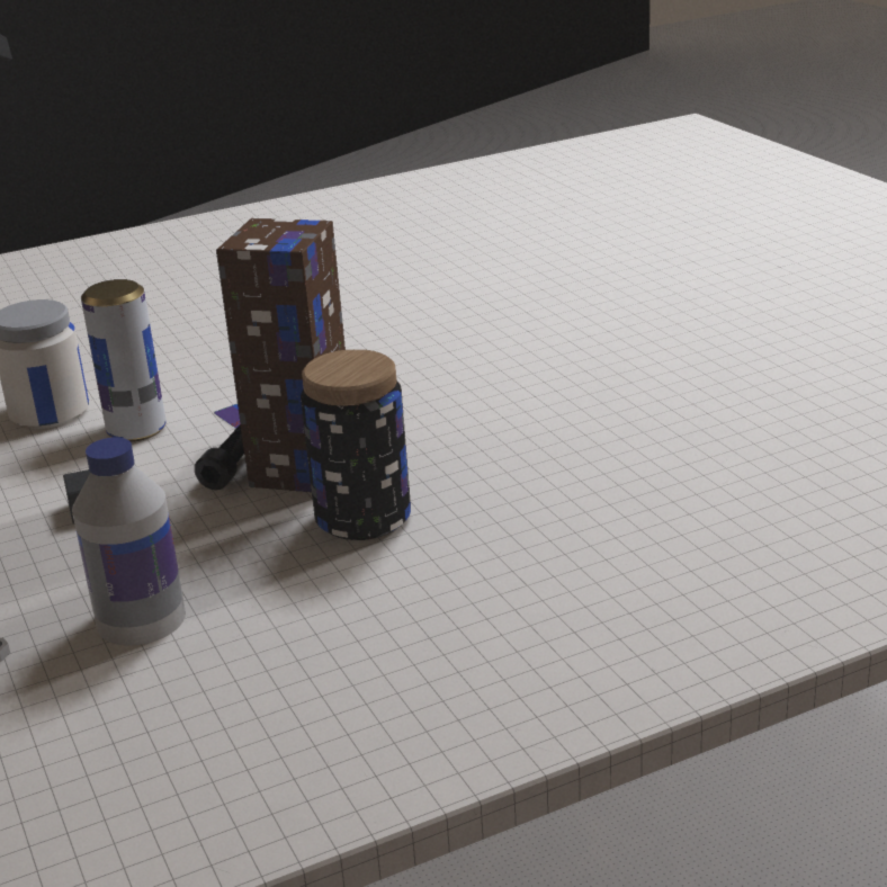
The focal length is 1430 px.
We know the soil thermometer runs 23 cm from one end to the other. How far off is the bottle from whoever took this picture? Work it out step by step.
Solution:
Real size ≈ 14.5 cm
Edges: (105, 438), (146, 643)
Apparent size = √((146 − 105)² + (643 − 438)²) = 209 px
Depth = focal length × real size / apparent size = 1430 × 14.5 / 209 = 99.2 cm
